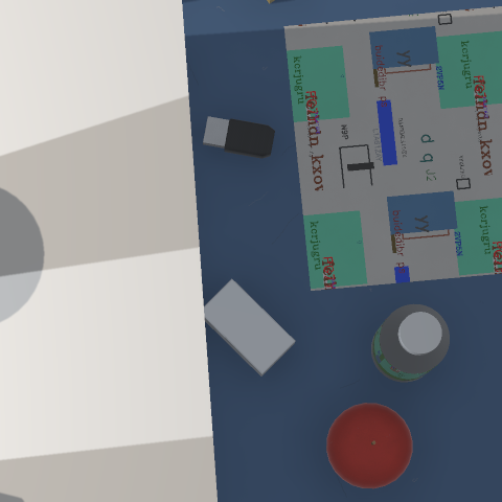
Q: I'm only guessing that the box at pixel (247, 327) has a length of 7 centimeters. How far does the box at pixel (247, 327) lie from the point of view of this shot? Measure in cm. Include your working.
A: Real size ≈ 6.8 cm
Edges: (214, 296), (279, 359)
Apparent size = sqrt((279 - 214)^2 + (359 - 296)^2) = 91 px
Focal length ≈ 2250 px
Depth = focal length * real size / apparent size = 2250 * 6.8 / 91 = 168.1 cm
